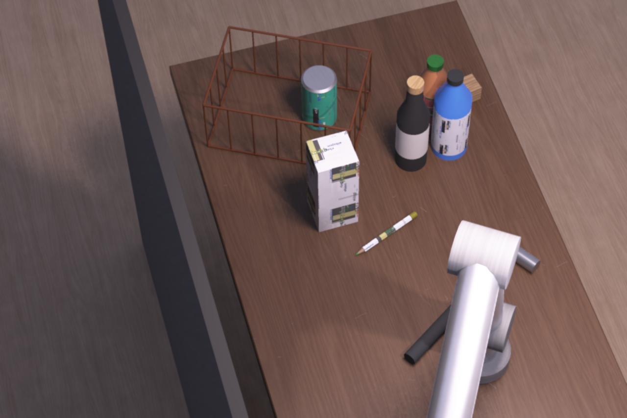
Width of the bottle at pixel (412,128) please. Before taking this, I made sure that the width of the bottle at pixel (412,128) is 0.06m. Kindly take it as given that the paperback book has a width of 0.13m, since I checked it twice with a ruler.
0.06m
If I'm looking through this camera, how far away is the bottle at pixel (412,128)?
around 2.97m
